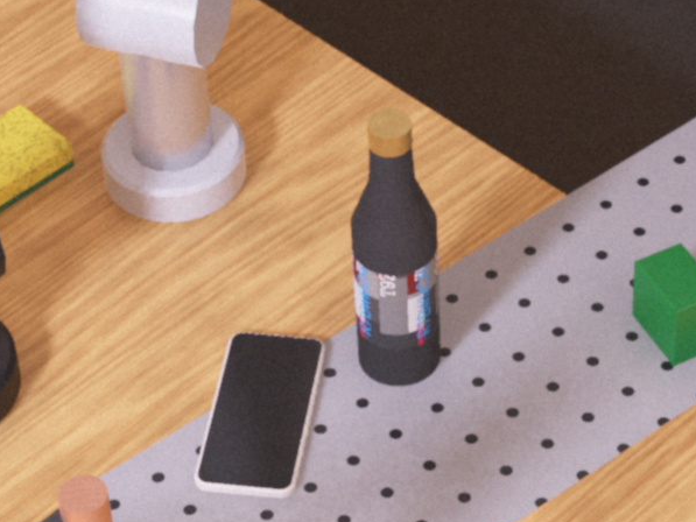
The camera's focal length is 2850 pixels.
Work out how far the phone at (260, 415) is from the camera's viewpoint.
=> 2.02 m
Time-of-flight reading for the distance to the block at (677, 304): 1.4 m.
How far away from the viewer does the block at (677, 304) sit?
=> 1.4 m
